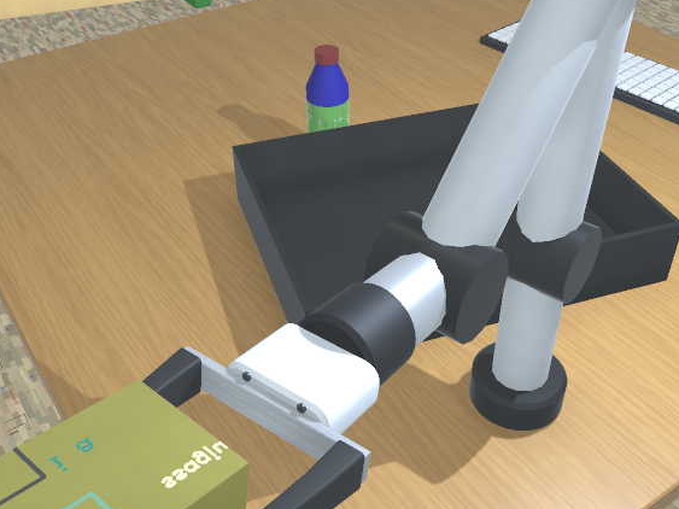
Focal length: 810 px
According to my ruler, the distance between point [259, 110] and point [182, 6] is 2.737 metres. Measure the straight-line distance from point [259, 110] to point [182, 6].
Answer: 2.737 metres
